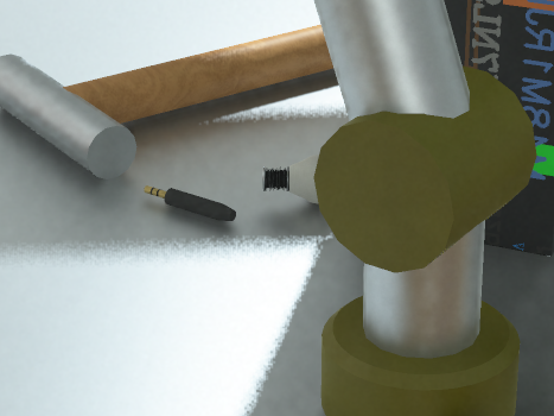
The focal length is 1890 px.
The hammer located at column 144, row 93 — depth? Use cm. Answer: ~94.2 centimetres
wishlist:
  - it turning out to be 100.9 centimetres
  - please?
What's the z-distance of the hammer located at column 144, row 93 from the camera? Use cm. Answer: ~94.2 centimetres
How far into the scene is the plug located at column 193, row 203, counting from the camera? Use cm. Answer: ~85.7 centimetres
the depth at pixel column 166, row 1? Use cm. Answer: ~111.3 centimetres
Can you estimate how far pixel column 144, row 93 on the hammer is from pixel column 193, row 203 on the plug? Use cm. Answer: ~10.5 centimetres
